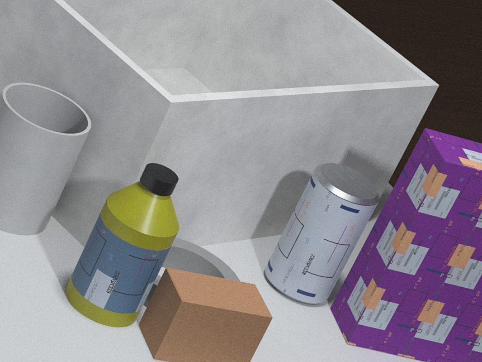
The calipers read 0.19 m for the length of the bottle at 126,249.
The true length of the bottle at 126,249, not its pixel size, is 0.19 m.
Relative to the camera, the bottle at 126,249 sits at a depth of 2.32 m.
